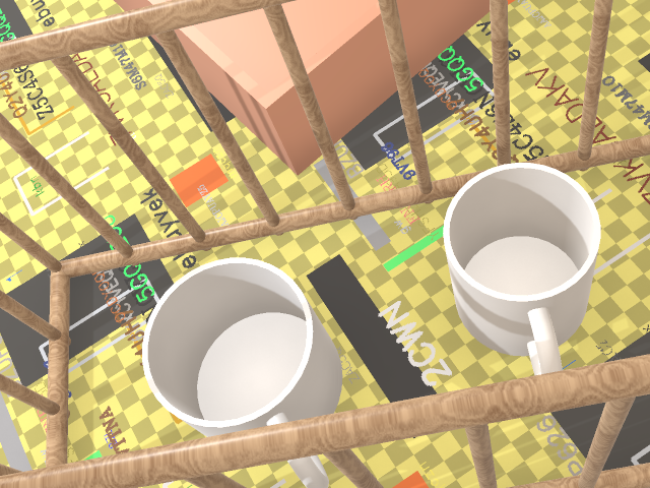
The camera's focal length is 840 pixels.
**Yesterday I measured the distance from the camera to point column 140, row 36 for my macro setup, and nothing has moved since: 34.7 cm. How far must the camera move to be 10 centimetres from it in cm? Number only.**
24.7

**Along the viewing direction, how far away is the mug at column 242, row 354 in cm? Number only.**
48.6

